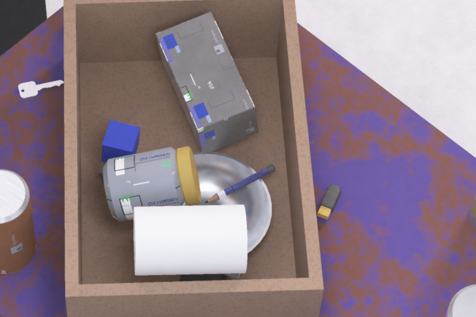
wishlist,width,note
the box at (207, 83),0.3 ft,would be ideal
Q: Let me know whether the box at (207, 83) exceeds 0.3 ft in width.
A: No.
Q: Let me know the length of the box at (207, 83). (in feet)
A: 0.5 ft.
